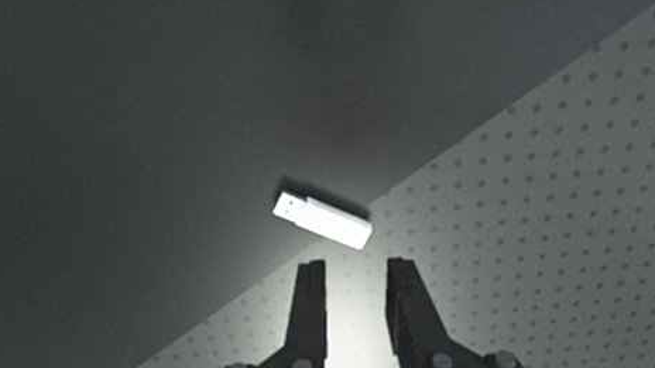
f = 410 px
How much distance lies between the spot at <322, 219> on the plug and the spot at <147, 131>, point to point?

9.1 cm

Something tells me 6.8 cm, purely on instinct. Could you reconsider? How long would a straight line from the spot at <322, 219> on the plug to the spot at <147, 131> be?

9.1 cm

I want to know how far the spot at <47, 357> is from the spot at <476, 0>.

29.9 cm

